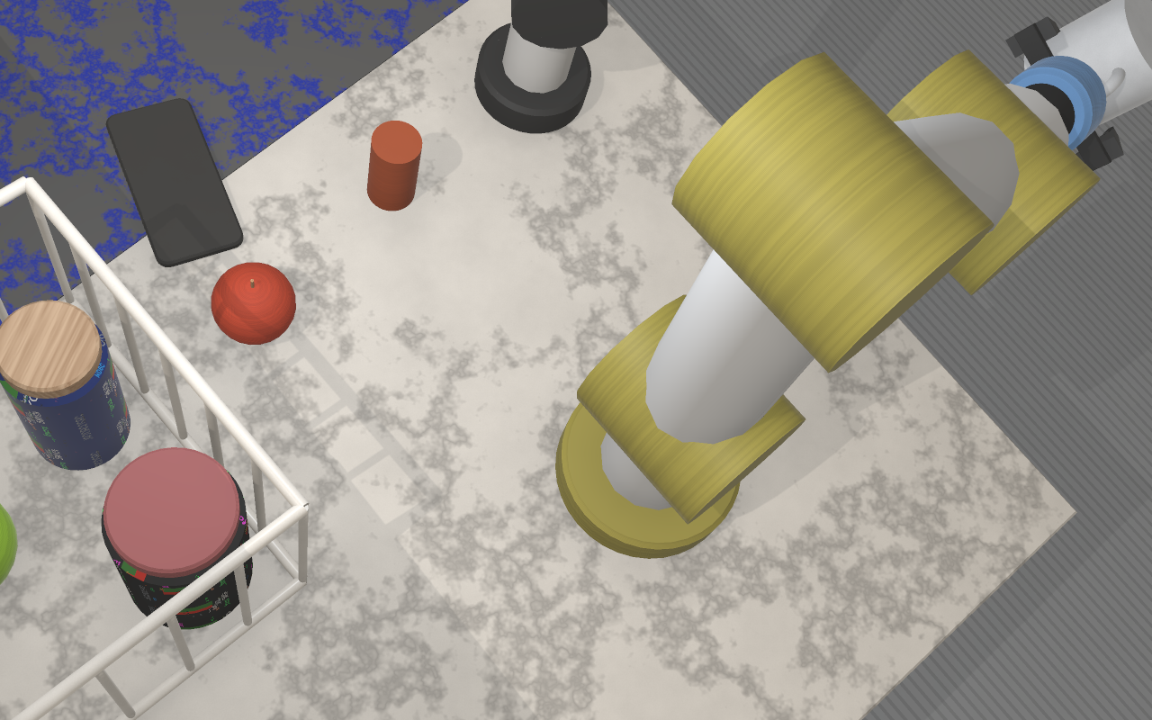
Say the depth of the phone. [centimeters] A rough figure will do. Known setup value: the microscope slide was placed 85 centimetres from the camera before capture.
106 centimetres
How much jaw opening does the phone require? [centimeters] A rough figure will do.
7 centimetres
